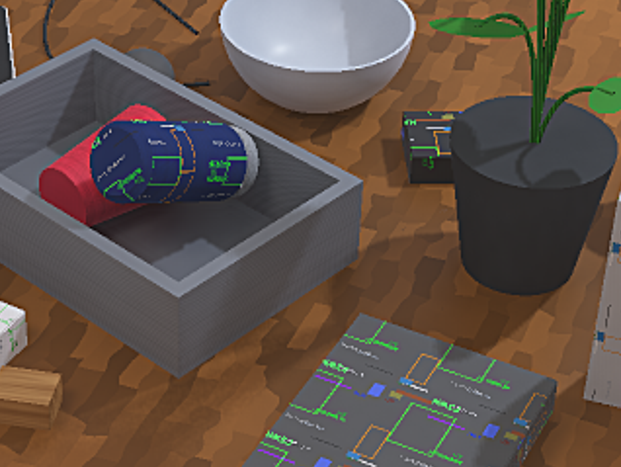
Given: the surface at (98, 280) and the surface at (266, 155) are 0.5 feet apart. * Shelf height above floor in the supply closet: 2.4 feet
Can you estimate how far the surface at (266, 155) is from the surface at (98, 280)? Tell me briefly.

It's 0.5 feet.

